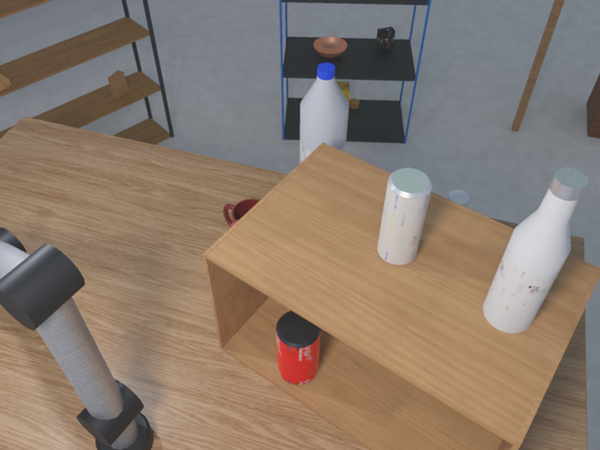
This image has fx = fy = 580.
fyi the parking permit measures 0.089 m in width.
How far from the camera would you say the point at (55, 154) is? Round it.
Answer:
1.31 m
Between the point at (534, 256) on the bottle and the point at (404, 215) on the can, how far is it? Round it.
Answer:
0.16 m
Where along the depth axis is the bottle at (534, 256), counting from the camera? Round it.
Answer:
0.62 m
